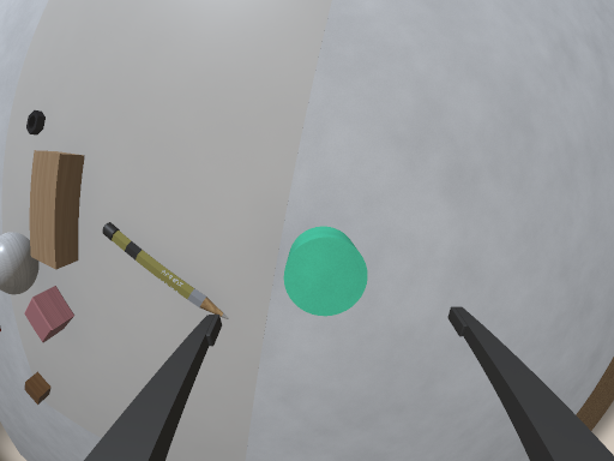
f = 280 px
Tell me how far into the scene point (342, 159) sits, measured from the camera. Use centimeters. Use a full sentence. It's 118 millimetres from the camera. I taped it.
Seen from the camera, point (342, 159) lies at a depth of 11.8 cm.
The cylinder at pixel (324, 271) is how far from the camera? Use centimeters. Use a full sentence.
The depth of the cylinder at pixel (324, 271) is 10.1 cm.
